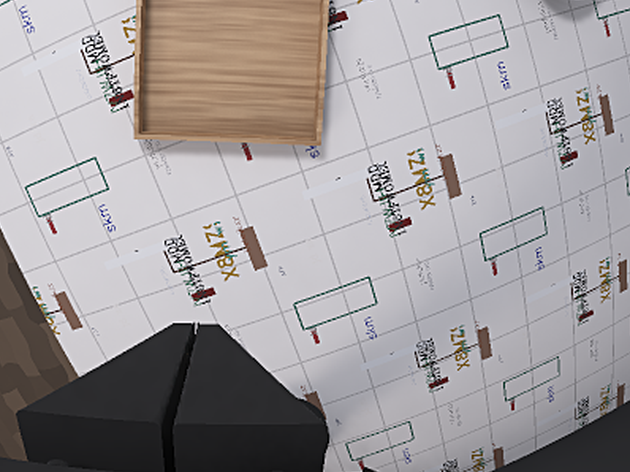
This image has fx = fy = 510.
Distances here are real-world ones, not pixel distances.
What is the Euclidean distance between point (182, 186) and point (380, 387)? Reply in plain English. It's about 26.1 centimetres.
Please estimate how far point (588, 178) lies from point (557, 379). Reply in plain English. About 22 centimetres apart.
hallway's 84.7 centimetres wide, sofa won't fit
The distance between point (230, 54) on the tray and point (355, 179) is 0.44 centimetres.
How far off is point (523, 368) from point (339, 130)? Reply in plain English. ~31.3 centimetres
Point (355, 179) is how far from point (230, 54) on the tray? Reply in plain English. I think there's been a mix-up: it looks like 13.7 centimetres, not 0.44 centimetres.
